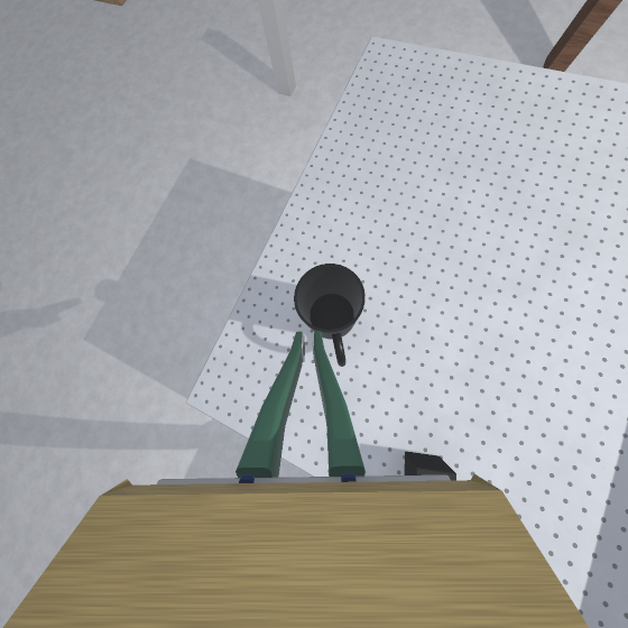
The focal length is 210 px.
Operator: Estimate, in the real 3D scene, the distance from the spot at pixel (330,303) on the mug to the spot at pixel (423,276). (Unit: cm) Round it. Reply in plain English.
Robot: roughly 14cm
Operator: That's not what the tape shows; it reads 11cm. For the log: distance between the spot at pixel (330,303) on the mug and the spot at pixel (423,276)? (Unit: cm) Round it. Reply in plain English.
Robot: Straight line: 11cm.
